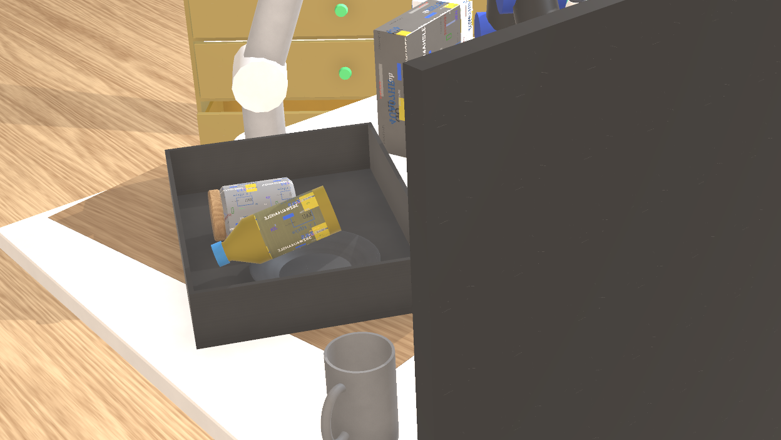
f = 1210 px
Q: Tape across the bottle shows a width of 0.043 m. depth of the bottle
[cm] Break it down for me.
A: True size = 4.3 cm (your figure)
Opposite edges: (264, 209), (282, 253)
Size in pixels = √((282 − 264)² + (253 − 209)²) = 48 px
Depth = focal length × true size / size in pixels = 1210 × 4.3 / 48 = 108.4 cm
